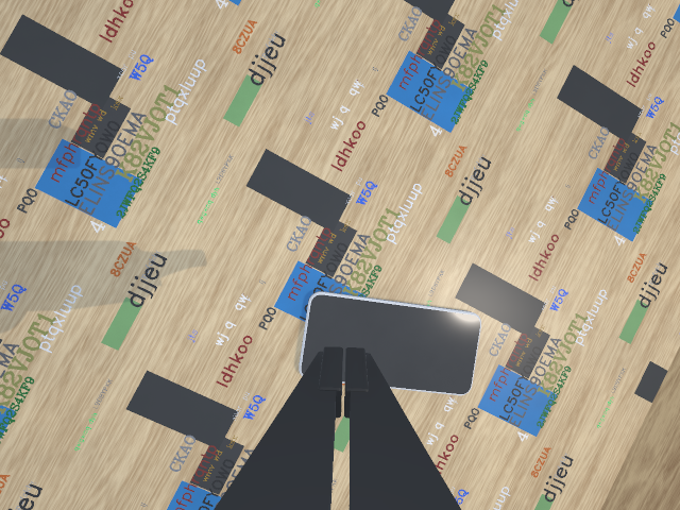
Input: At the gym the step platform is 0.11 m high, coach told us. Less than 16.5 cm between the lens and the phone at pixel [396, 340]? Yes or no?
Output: no
